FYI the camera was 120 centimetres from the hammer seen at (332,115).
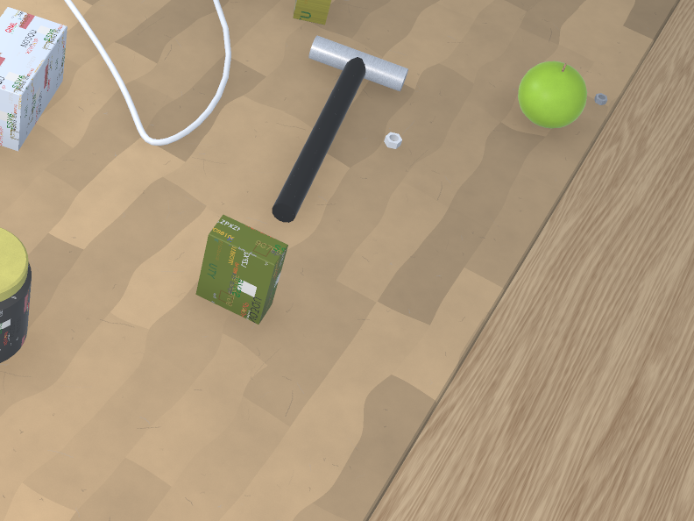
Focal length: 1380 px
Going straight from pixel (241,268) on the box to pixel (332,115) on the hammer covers 23.4 centimetres.
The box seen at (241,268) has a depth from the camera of 101.8 centimetres.
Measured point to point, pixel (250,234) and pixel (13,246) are 17.4 centimetres apart.
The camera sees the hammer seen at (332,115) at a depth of 120 centimetres.
